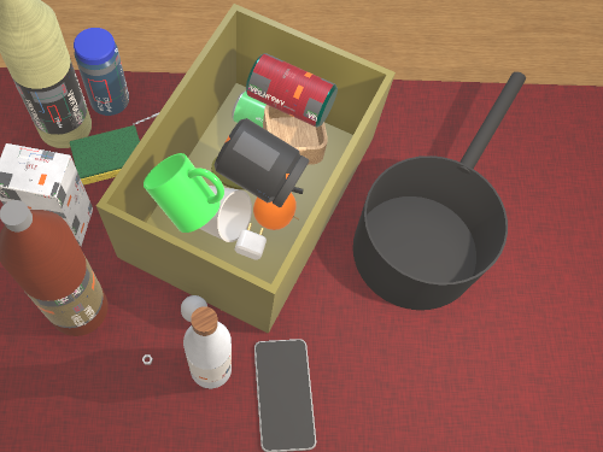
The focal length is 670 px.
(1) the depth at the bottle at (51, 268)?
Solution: Around 76 cm.
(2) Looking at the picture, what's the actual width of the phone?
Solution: That'd be about 7 cm.
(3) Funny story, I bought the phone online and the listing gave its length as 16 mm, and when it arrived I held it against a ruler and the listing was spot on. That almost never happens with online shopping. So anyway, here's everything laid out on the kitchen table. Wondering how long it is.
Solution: That 16 mm doesn't fit this picture. I'd estimate 16 cm.
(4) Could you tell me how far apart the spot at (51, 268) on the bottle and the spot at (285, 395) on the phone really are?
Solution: About 38 cm.
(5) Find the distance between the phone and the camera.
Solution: Depth: 95 cm.
